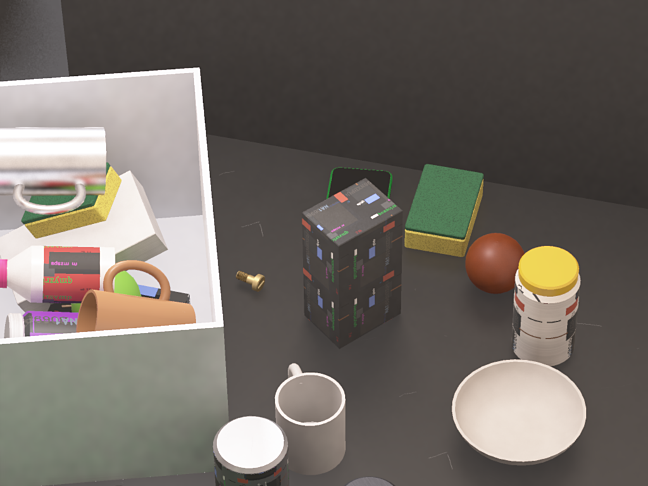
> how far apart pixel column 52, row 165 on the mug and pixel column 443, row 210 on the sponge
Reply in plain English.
About 0.46m apart.
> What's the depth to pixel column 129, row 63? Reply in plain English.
It's roughly 3.25m from the lens.
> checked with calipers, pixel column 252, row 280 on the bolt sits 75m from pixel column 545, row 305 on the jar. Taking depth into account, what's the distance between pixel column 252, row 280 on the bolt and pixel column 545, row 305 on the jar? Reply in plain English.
That 75m doesn't fit this picture. I'd estimate 0.35m.
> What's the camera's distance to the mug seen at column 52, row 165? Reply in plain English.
Roughly 2.62m.
